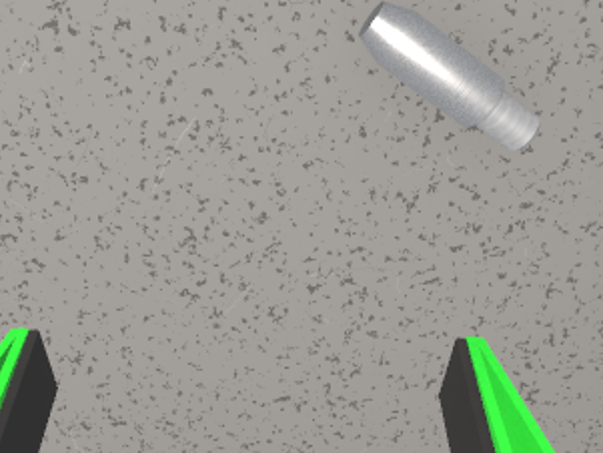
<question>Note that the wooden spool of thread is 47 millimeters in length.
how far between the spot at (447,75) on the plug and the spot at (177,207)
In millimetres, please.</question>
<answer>72</answer>
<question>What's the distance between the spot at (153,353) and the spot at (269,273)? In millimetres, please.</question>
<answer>41</answer>
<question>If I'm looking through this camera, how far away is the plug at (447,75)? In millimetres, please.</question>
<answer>149</answer>
